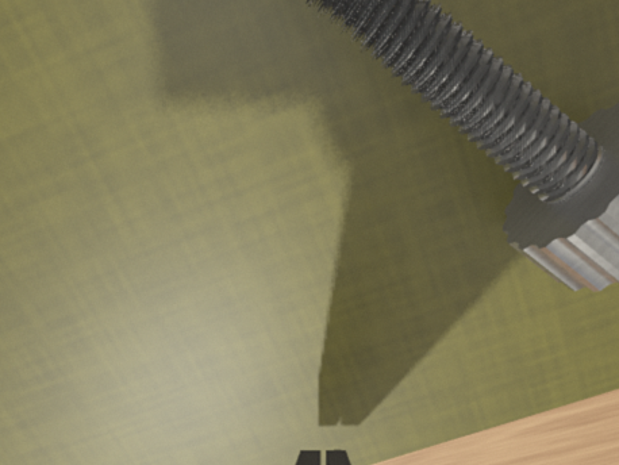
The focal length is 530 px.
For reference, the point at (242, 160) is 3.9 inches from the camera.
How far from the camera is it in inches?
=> 3.9 inches
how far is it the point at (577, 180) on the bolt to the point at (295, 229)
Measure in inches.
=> 2 inches
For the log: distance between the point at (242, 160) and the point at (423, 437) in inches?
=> 2.9 inches
